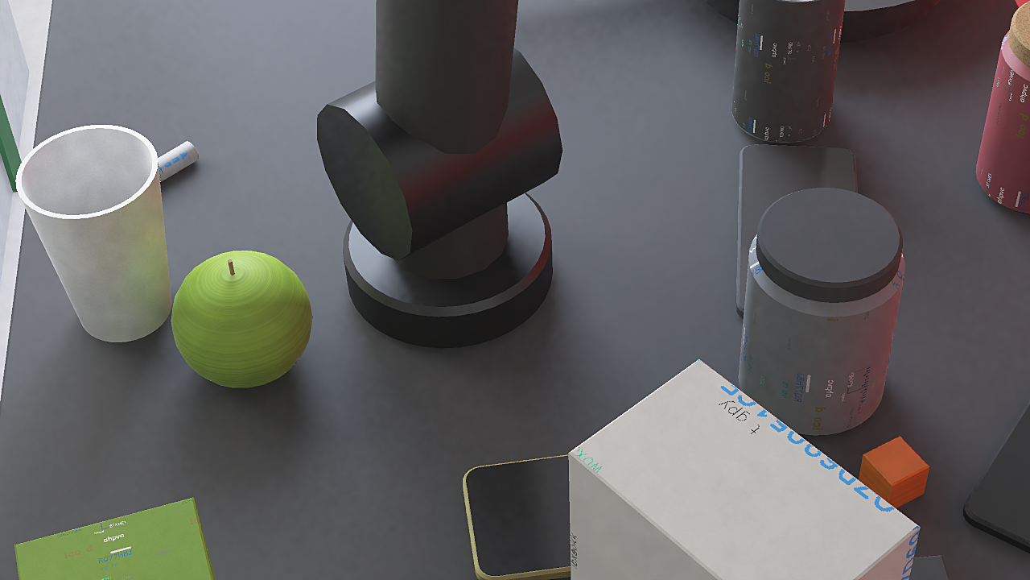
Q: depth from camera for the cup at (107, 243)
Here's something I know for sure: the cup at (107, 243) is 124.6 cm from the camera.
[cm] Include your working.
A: Distance ~ 124.6 cm (your figure)
There's nothing to calculate: the depth is 124.6 cm.
